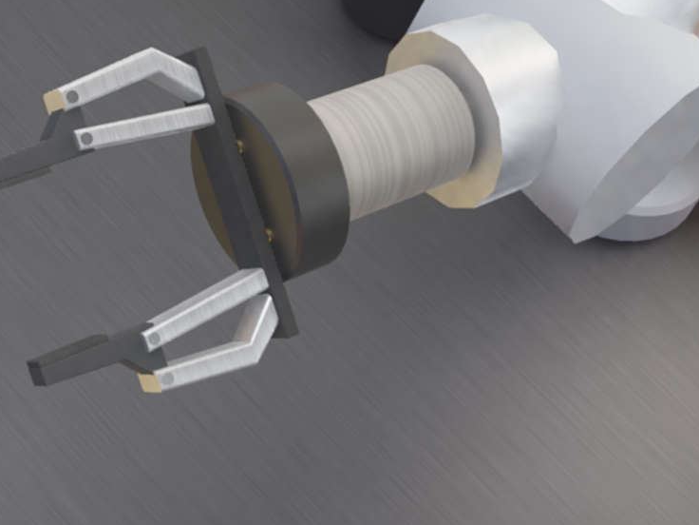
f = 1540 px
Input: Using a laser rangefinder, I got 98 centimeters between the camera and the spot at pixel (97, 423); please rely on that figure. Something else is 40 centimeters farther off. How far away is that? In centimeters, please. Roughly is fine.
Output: 138 centimeters
